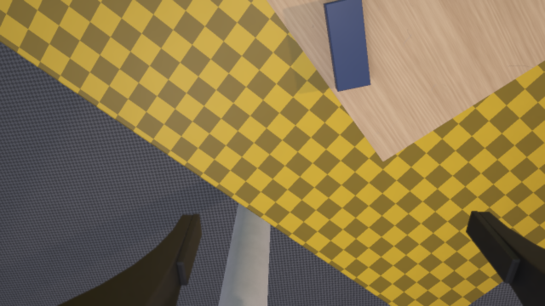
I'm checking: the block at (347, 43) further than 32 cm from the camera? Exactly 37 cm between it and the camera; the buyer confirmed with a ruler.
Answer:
yes
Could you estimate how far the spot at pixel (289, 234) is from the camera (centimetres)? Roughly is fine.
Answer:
49 cm
